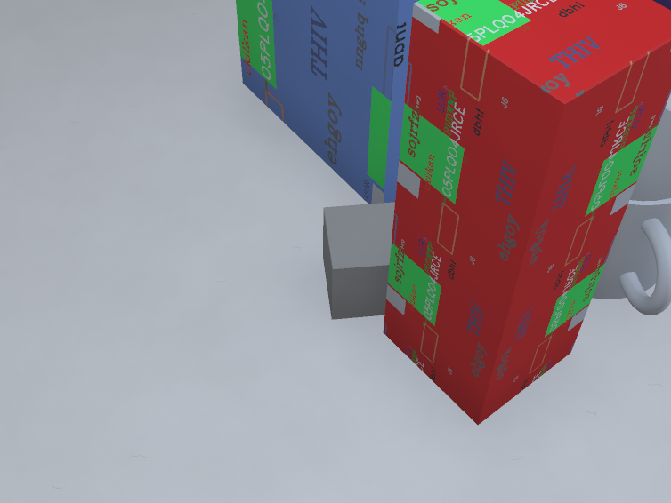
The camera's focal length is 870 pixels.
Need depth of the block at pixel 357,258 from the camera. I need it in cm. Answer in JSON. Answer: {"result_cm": 46.2}
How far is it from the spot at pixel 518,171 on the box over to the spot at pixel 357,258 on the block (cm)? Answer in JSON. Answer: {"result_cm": 15.3}
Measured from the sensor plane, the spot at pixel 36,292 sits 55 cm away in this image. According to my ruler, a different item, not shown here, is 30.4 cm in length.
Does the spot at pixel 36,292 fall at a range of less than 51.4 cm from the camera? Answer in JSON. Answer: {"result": false}
